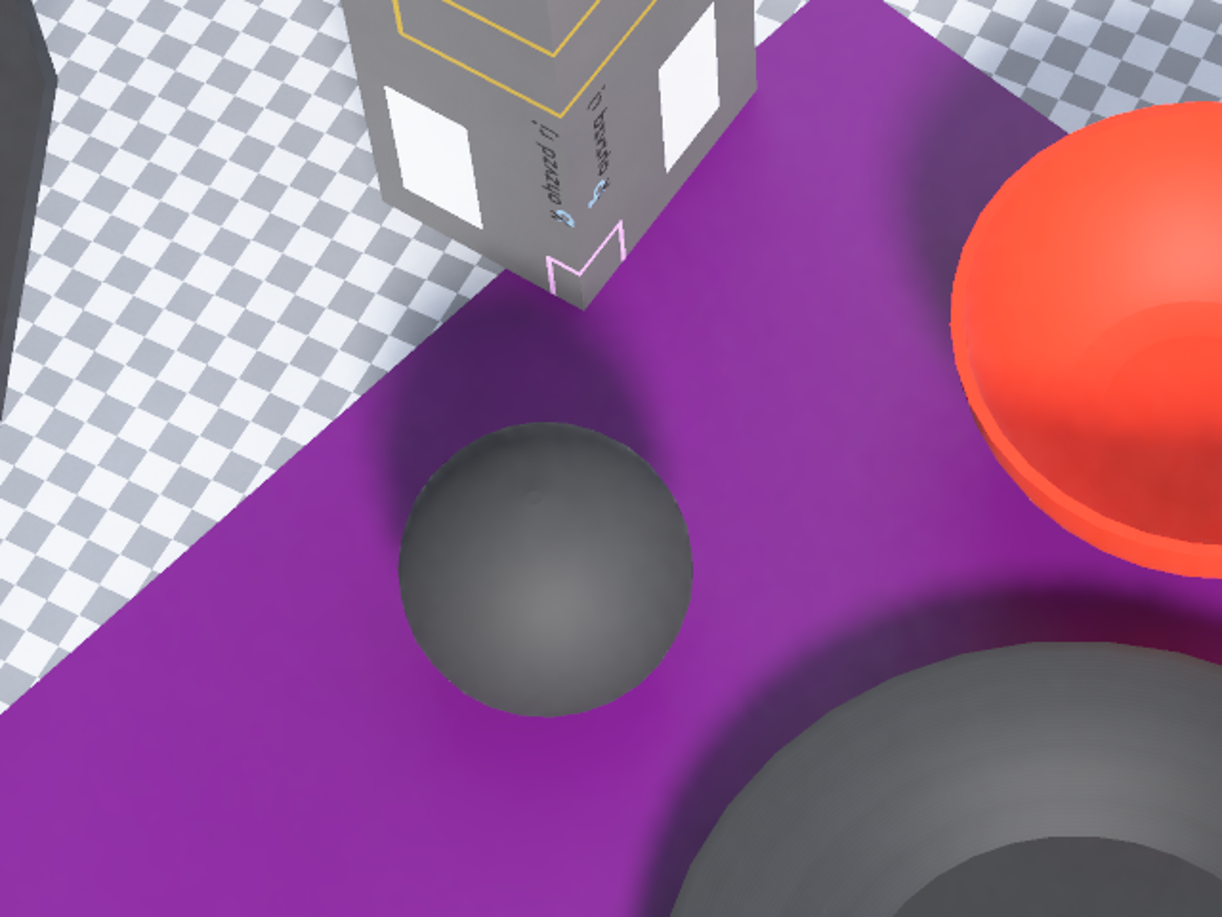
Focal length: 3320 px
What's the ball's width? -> 2.6 inches or so.
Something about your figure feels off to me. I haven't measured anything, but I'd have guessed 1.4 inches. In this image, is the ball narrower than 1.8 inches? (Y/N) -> N
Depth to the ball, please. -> Somewhere near 28.3 inches.
